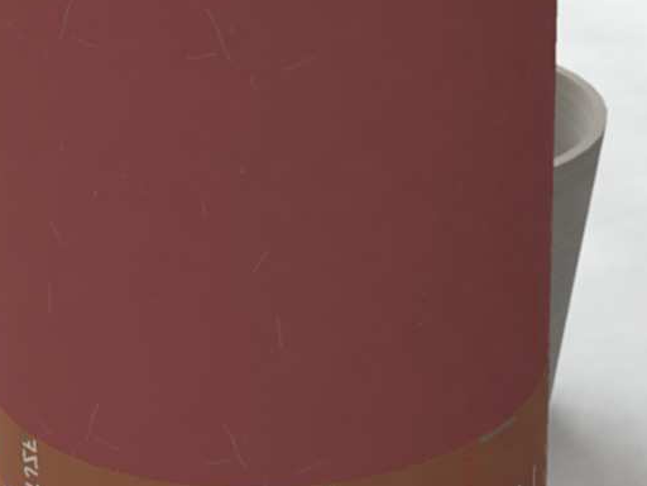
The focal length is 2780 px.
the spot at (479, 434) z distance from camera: 40.6 cm
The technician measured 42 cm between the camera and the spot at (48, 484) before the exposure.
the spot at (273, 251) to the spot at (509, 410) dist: 5.5 cm
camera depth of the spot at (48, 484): 42 cm
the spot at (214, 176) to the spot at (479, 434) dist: 6.4 cm
